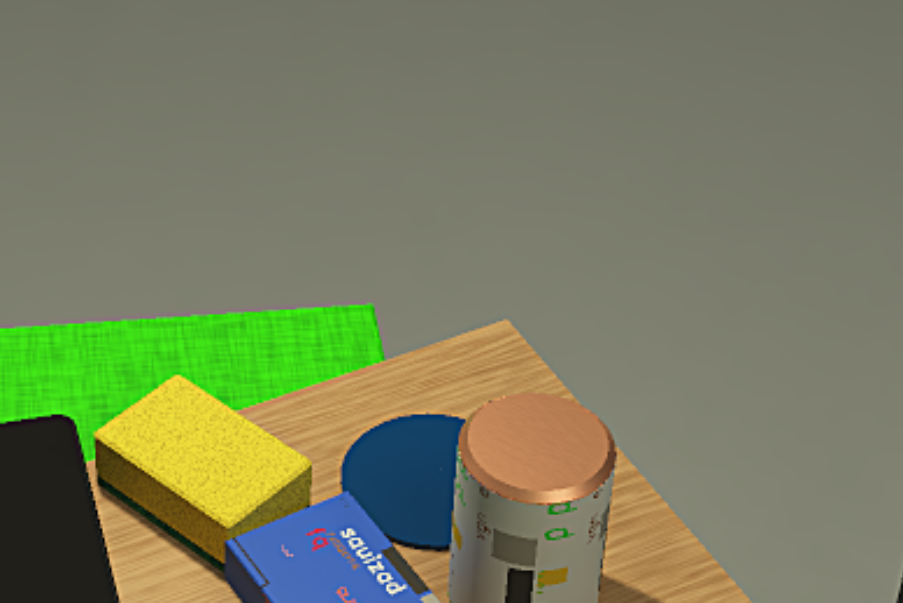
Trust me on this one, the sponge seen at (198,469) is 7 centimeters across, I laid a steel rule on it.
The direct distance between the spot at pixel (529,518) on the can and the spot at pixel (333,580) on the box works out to 11.3 centimeters.
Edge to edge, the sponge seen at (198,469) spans 7 centimeters.
